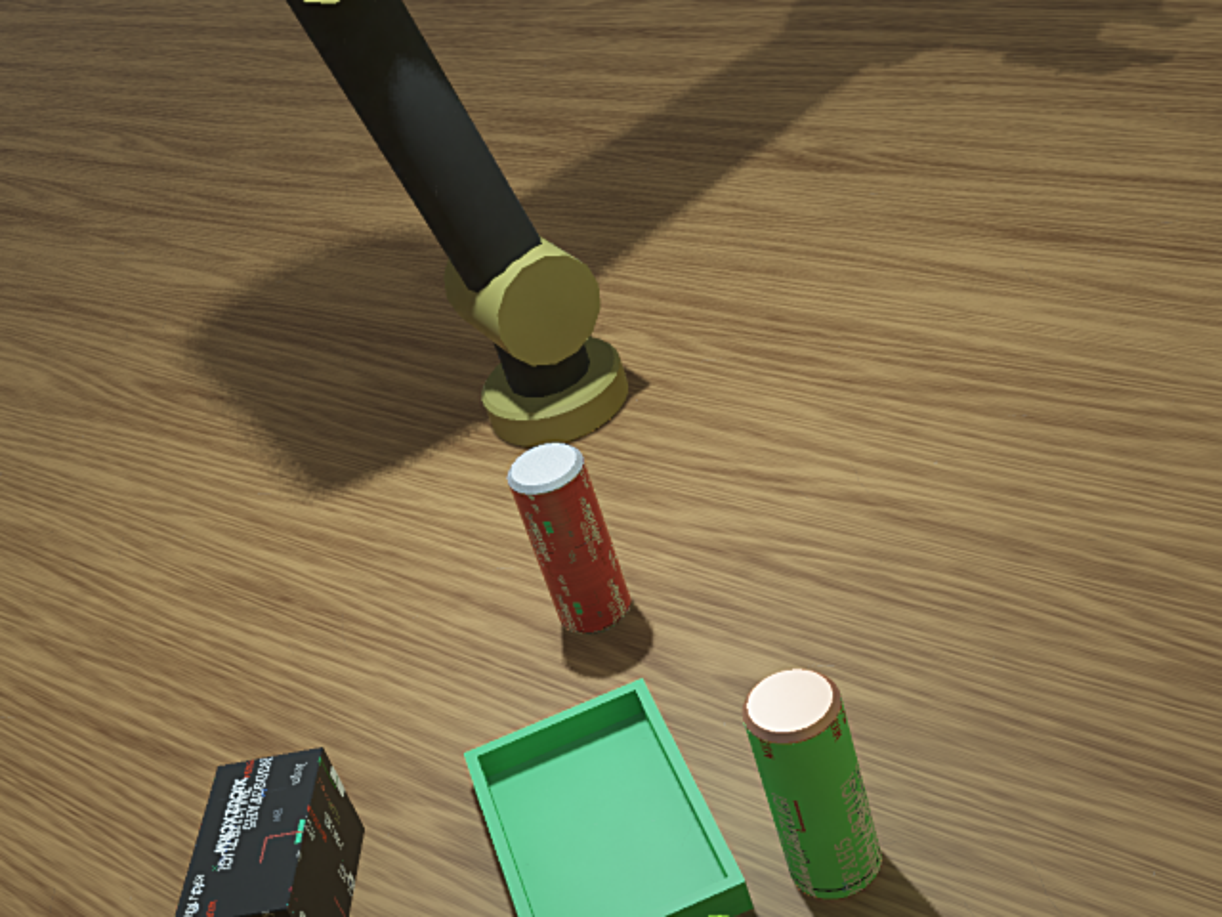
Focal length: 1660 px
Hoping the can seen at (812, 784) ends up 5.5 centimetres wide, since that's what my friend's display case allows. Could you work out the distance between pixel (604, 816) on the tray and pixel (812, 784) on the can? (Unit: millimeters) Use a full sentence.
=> A straight line from pixel (604, 816) on the tray to pixel (812, 784) on the can would be 192 millimetres long.
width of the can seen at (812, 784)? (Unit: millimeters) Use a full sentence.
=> For the can seen at (812, 784), the width is 52 millimetres.
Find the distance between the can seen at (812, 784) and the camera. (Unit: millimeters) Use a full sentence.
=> Seen from the camera, the can seen at (812, 784) lies at a depth of 871 millimetres.
